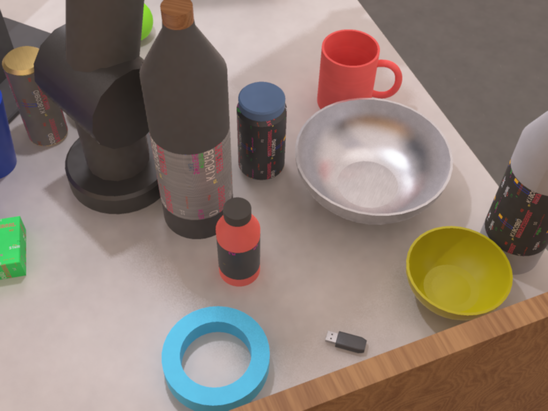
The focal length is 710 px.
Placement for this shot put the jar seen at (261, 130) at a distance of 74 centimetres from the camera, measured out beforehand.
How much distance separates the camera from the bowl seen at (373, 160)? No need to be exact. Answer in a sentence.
That's 83 centimetres.
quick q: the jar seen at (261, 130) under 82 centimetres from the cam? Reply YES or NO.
YES
